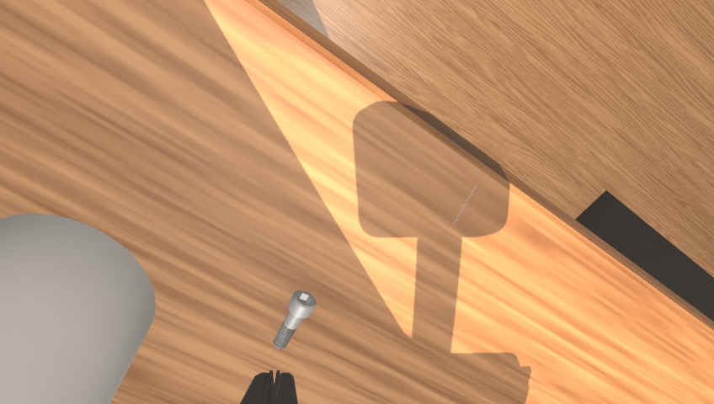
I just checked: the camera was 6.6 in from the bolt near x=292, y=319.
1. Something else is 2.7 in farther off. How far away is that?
9.3 in.
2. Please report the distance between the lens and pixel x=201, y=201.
About 6 in.
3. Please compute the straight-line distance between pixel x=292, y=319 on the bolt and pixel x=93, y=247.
About 2.9 in.
